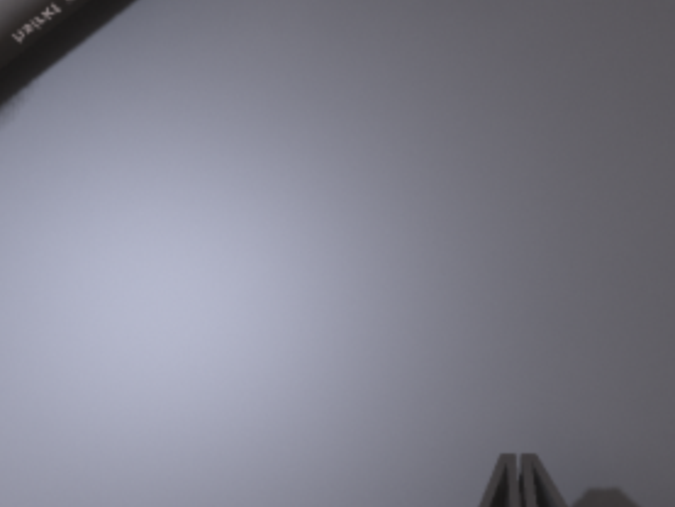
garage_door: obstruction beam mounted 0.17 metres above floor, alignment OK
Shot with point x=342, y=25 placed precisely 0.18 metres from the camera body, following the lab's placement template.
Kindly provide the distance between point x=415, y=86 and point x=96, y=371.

0.081 metres.

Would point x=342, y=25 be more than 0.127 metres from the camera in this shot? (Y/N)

Y.

